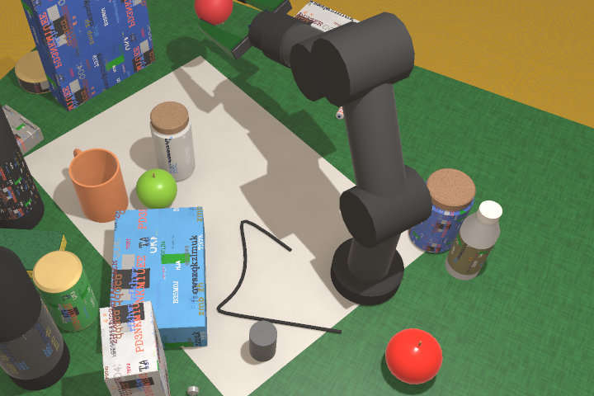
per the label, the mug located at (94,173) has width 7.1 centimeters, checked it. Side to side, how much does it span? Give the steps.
Actual span = 7.1 cm (your figure)
Answer: 7.1 cm
